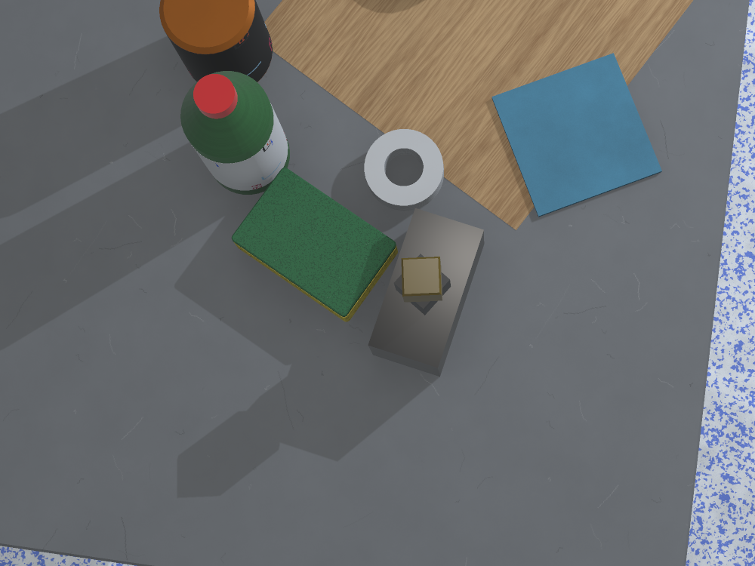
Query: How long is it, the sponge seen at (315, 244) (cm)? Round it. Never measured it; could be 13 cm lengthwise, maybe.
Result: ~12 cm
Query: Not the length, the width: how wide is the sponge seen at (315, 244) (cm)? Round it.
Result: ~7 cm
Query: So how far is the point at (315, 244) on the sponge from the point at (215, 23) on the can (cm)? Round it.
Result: ~19 cm
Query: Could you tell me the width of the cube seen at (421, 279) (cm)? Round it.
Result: ~3 cm
